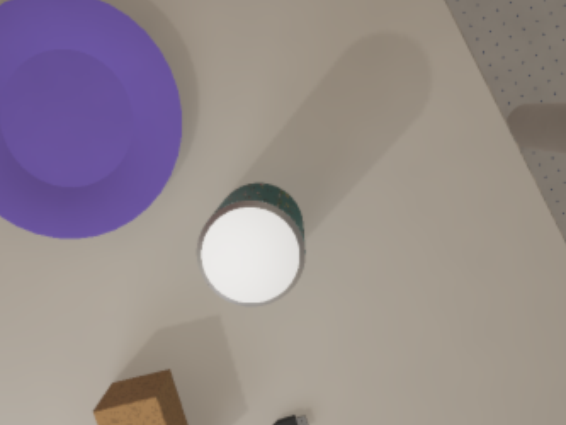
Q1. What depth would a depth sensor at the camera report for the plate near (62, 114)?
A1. 19.5 inches

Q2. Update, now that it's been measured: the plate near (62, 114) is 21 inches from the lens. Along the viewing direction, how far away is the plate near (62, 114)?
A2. 21 inches

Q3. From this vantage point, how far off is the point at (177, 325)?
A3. 22.4 inches

